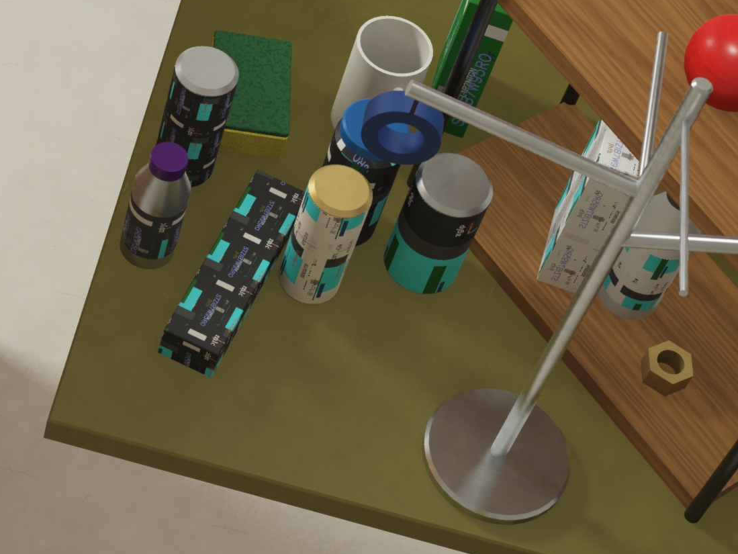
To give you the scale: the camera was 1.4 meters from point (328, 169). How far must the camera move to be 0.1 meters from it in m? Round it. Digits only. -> 1.3
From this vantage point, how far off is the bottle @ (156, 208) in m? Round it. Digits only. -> 1.4
